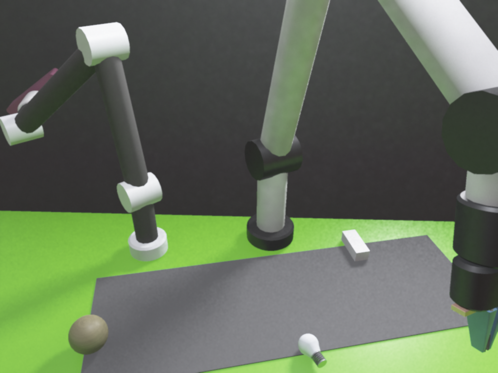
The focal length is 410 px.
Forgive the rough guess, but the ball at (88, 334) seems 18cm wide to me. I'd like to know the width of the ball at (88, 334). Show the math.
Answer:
Depth: about 59.8 cm
Opposite edges: (68, 334), (107, 334)
Span in pixels = 107 - 68 = 39 px
True span = depth * span in pixels / focal length = 59.8 * 39 / 410 = 5.7 cm
